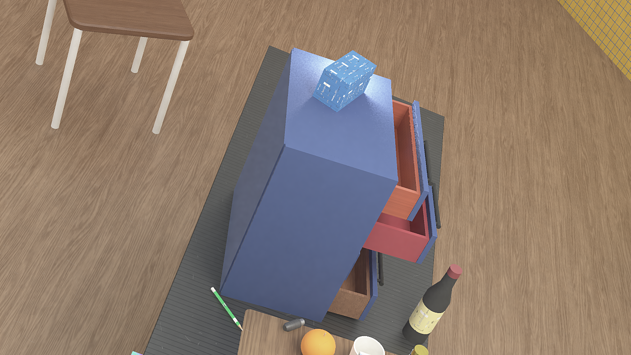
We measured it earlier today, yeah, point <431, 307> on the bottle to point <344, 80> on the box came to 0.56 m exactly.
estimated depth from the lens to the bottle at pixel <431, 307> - 2.13 m.
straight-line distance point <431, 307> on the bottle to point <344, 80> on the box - 0.56 m.
